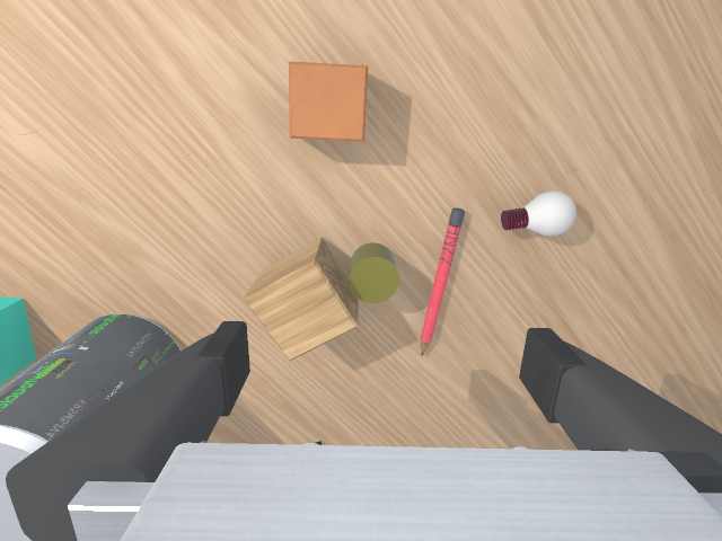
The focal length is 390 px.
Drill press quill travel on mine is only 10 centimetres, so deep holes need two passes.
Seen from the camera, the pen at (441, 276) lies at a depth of 25 centimetres.
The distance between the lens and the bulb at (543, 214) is 22 centimetres.
